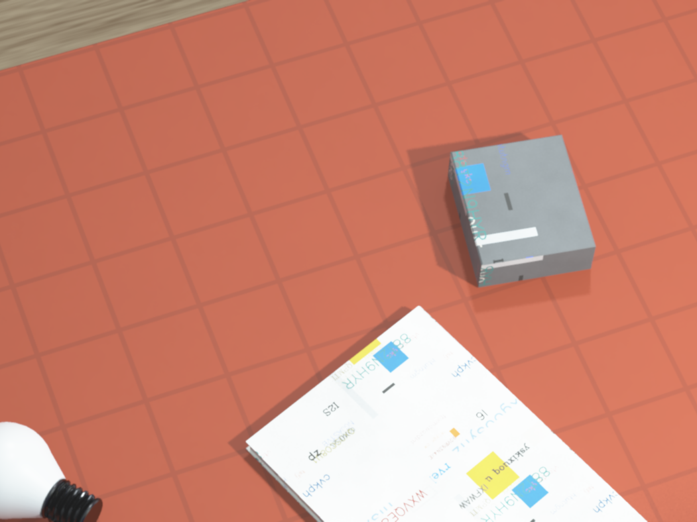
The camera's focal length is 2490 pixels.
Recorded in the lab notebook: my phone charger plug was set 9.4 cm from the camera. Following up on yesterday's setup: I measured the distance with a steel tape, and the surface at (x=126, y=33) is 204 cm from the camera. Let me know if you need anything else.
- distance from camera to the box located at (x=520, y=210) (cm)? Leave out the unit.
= 111
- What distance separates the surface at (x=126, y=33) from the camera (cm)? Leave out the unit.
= 204
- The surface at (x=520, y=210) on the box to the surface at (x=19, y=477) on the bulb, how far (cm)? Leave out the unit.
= 26
